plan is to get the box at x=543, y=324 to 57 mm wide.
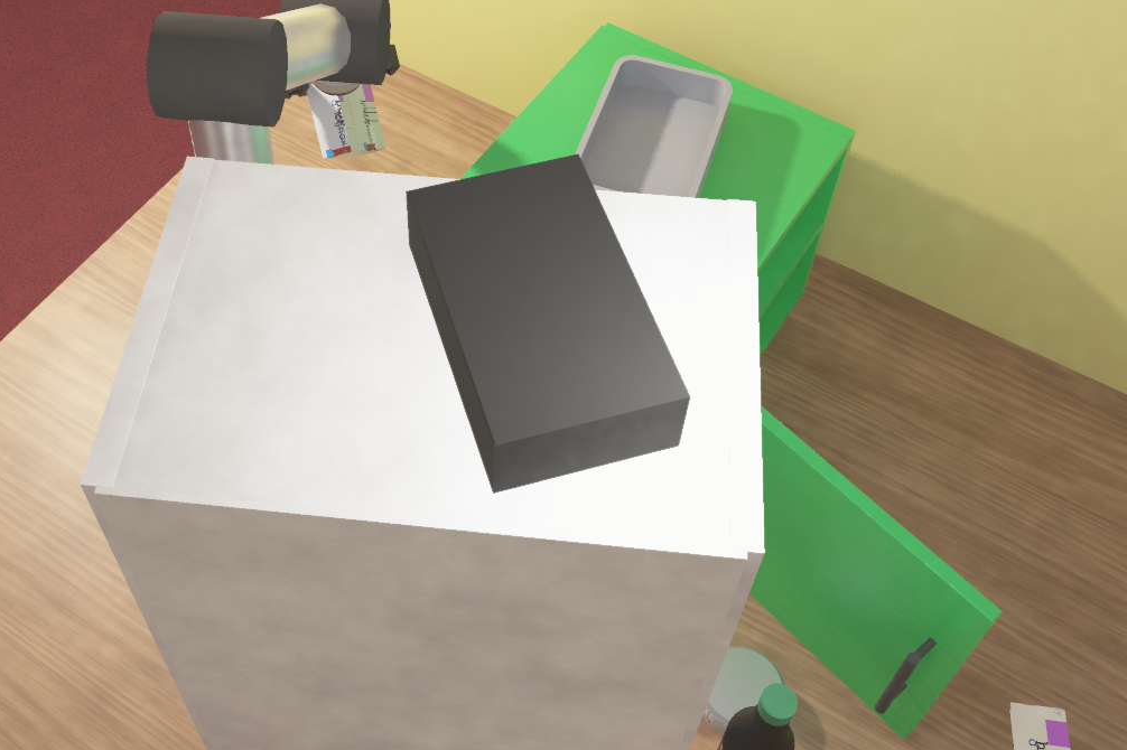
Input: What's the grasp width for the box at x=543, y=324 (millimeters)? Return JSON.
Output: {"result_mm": 98}
